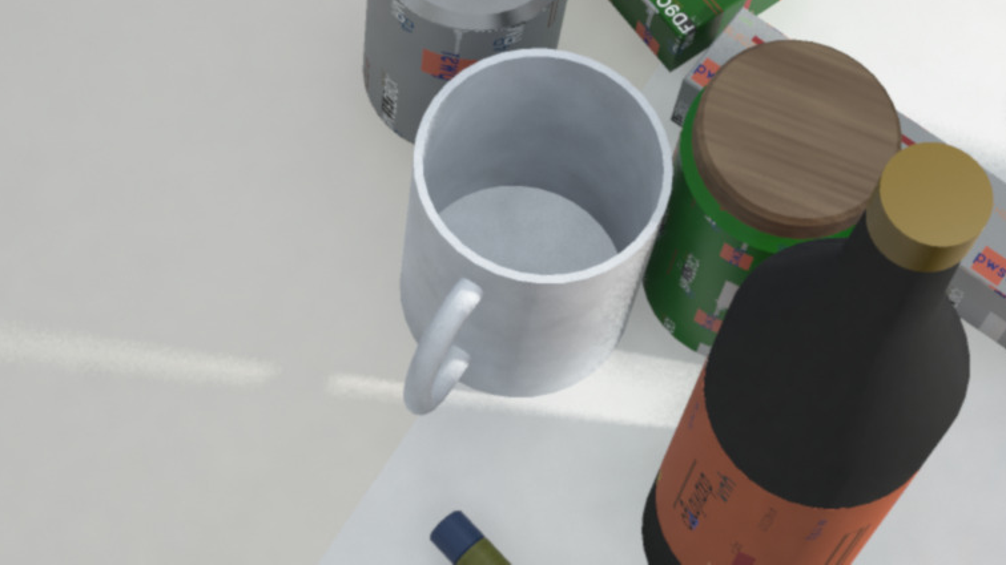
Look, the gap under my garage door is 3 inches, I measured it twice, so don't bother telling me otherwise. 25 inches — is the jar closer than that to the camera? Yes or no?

No.

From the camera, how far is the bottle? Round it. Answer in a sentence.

It's roughly 28 inches from the lens.

